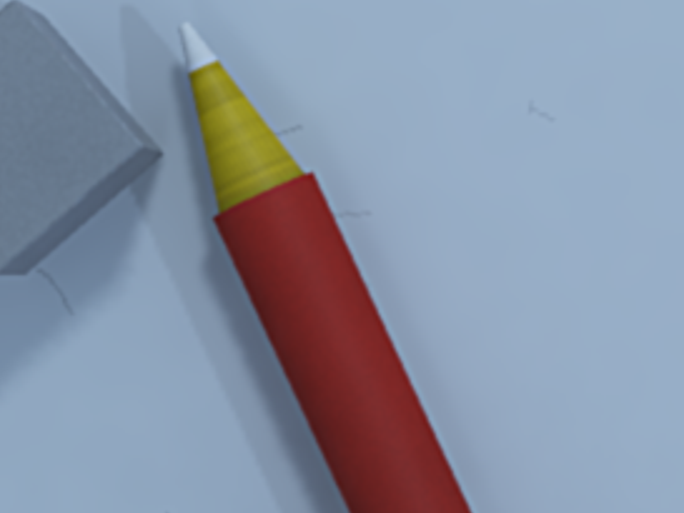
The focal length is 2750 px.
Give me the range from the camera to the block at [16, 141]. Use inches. 12.9 inches
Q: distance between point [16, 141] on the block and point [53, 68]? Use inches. 0.4 inches
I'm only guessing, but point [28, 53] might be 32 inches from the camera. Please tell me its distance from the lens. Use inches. 12.9 inches
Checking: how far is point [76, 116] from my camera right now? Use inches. 12.9 inches
